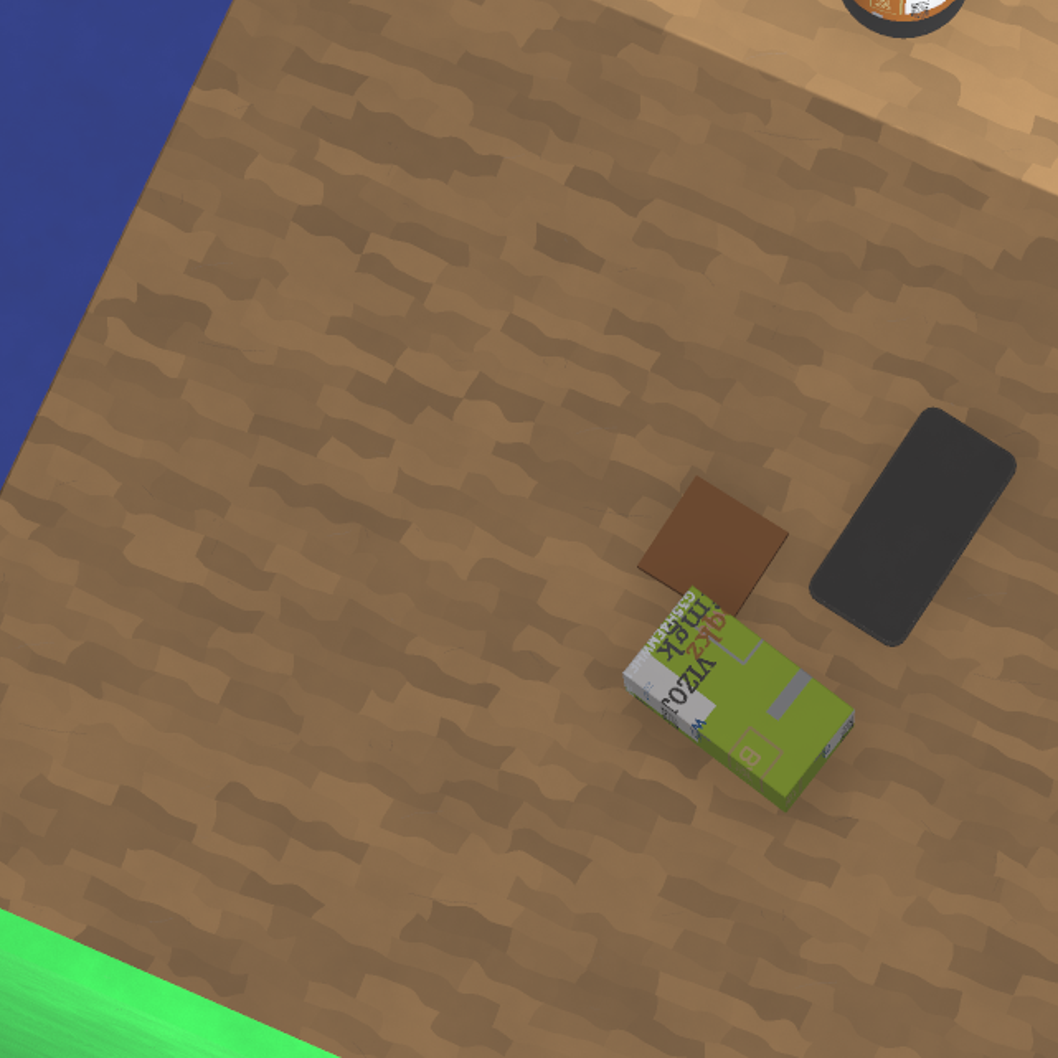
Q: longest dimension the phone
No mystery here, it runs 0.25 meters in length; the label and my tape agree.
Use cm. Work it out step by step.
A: Physical size ≈ 25.0 cm (from the question)
So the length is 25.0 cm.
